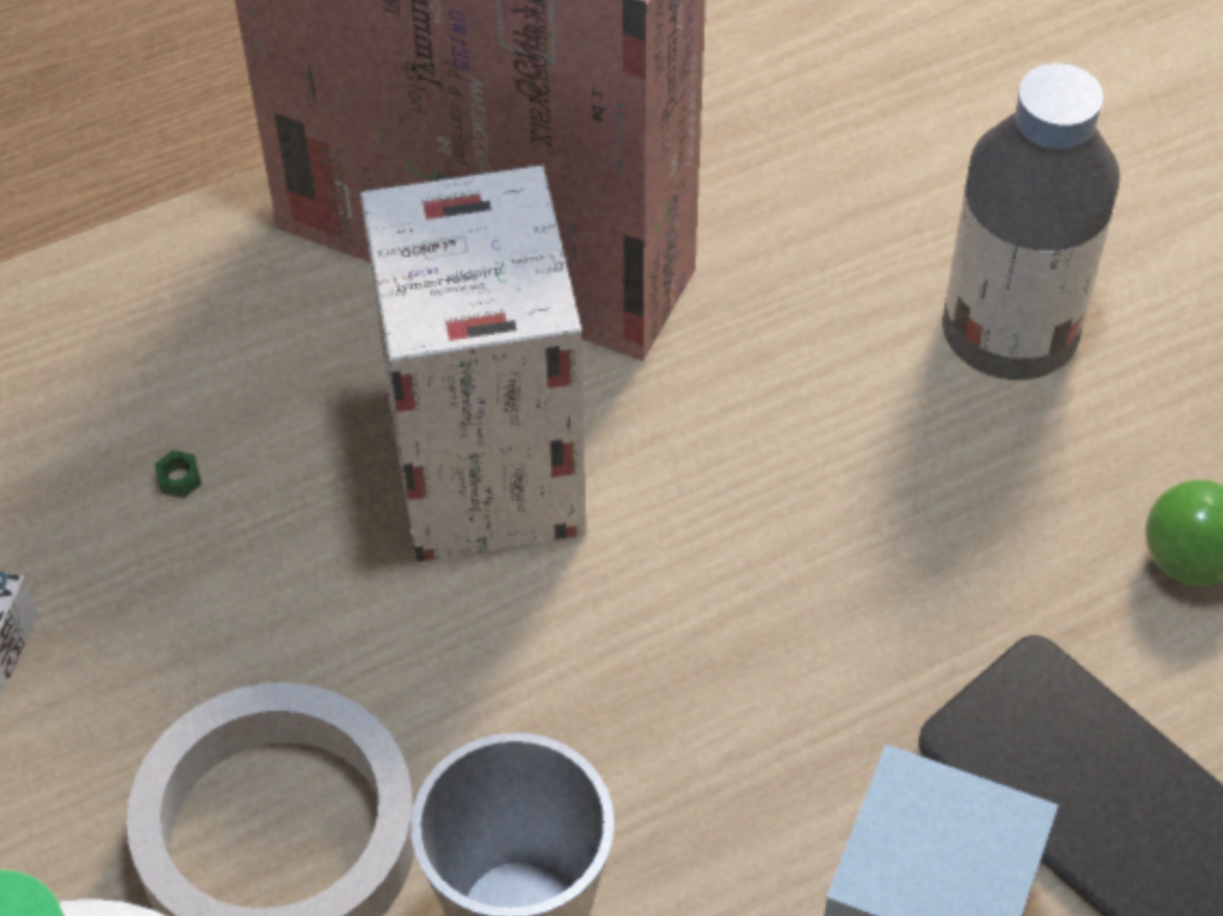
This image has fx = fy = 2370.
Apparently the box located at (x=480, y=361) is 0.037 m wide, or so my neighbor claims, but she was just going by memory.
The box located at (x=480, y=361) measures 0.067 m across.
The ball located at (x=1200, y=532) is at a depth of 0.87 m.
